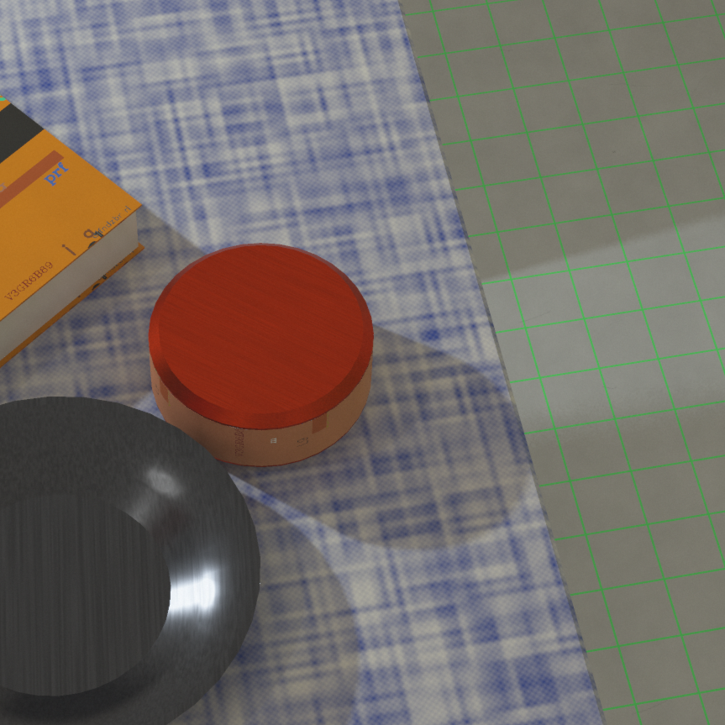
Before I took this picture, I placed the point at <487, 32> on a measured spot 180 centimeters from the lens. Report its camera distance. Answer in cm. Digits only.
180
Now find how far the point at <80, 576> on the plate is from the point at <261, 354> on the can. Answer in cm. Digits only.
8.4
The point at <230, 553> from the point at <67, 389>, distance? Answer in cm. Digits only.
8.3
